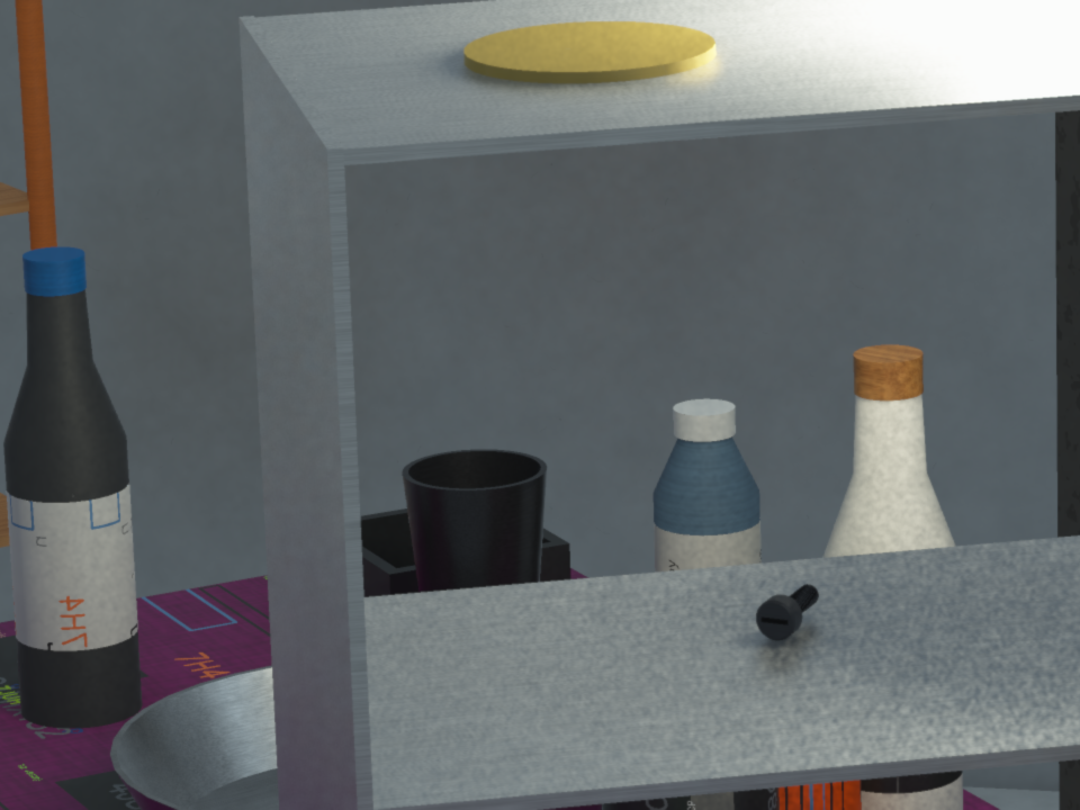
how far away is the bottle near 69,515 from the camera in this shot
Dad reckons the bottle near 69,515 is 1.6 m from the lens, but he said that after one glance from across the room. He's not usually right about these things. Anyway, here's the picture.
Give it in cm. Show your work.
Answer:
Real span ≈ 5.9 cm
Edges: (7, 491), (128, 483)
Apparent span = sqrt((128 - 7)^2 + (491 - 483)^2) = 121 px
Focal length ≈ 4940 px
Depth = focal length * real span / apparent span = 4940 * 5.9 / 121 = 240.9 cm
